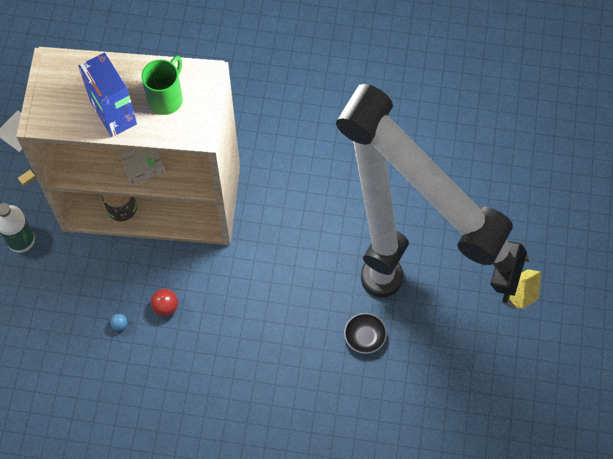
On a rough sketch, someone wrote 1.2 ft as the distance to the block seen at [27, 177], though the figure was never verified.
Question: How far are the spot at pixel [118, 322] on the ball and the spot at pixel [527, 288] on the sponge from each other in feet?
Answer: Roughly 3.2 ft.

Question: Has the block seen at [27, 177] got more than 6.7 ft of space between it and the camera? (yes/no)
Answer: Yes.

